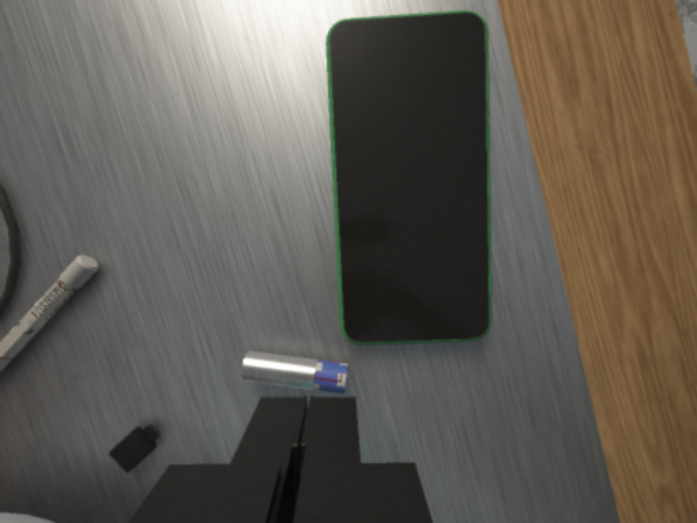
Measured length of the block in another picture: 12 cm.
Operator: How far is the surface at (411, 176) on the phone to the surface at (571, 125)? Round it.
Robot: 8 cm
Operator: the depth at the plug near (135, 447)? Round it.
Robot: The camera is 18 cm from the plug near (135, 447).
